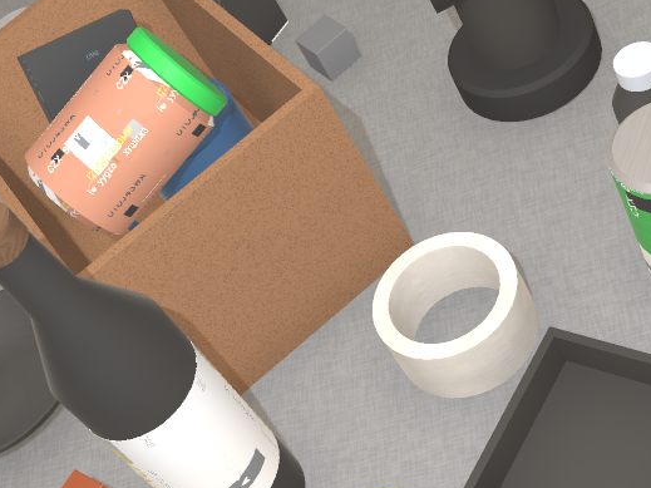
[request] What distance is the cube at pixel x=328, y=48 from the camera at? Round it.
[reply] Approximately 1.04 meters.
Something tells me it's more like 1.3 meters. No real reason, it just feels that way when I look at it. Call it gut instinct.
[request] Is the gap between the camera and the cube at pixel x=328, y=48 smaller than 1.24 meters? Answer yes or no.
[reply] Yes.
